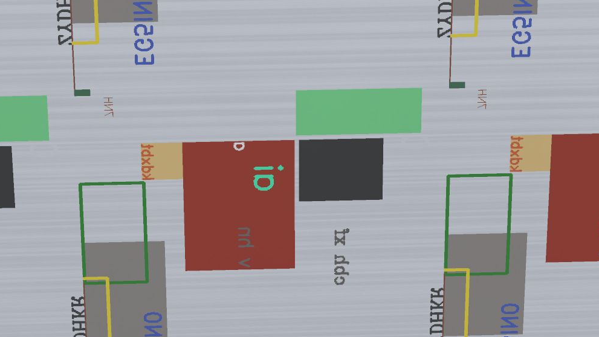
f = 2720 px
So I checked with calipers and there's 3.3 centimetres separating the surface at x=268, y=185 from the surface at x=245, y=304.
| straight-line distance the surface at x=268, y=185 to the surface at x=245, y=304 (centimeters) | 3.3 |
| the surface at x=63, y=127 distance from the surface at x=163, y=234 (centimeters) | 3.6 |
